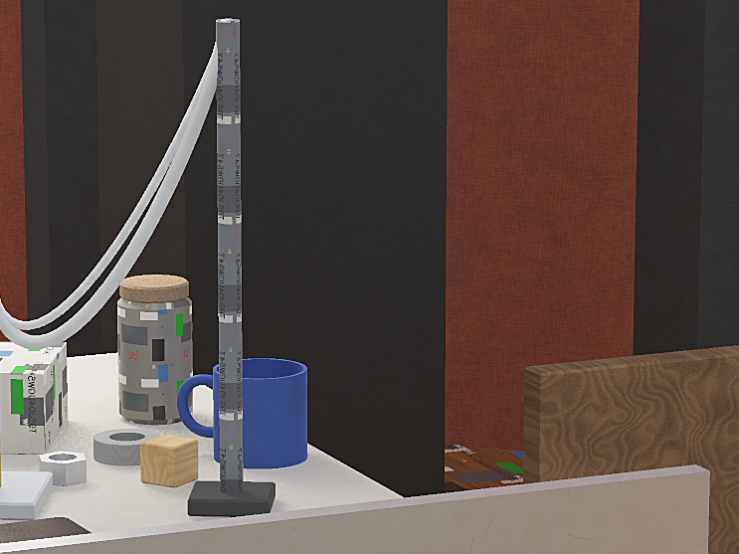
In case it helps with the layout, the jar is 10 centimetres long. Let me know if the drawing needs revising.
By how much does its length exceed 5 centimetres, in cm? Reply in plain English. Going by the figure you gave, it's 5 centimetres.
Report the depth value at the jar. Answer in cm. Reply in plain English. The camera is 230 centimetres from the jar.
